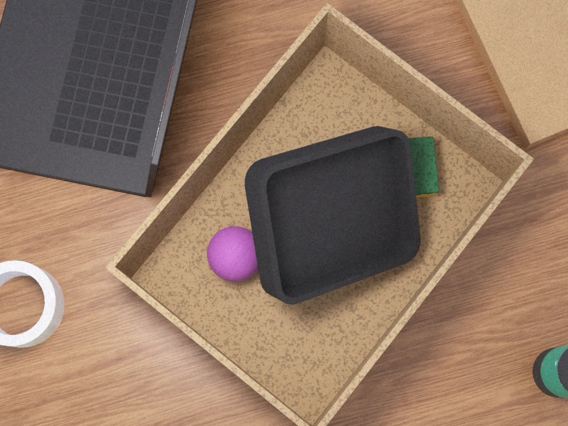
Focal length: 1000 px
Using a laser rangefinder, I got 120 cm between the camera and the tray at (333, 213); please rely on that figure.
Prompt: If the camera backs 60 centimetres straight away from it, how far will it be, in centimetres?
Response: Going by the figure you gave, it's 180 centimetres.

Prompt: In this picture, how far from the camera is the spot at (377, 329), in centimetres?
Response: That's 124.8 centimetres.

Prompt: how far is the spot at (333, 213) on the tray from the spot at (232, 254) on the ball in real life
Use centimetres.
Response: I get 13 centimetres.

